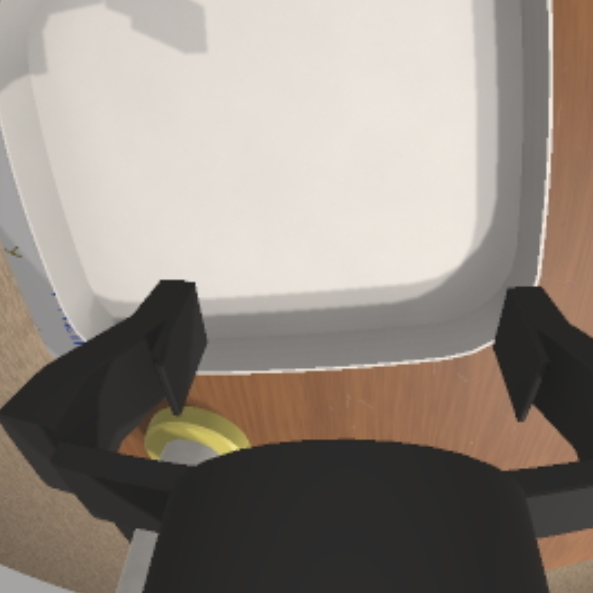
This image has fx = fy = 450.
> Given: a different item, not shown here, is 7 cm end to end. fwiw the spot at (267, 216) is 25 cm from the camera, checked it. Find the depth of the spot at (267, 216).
25 cm
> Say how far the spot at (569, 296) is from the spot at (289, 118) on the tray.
21 cm
